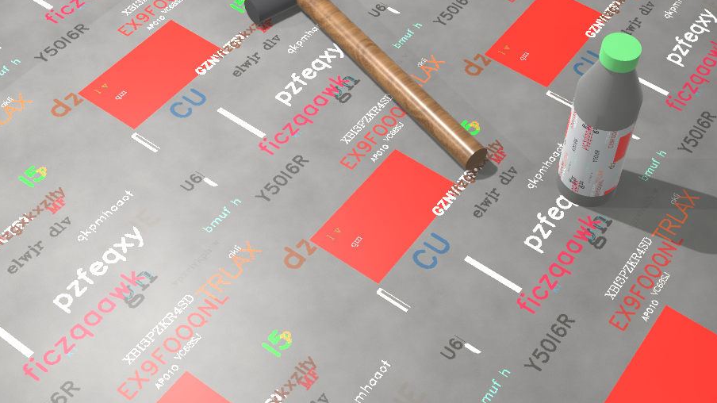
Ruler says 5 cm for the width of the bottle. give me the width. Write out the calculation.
Actual size ≈ 5.0 cm, as given
Answer: 5.0 cm
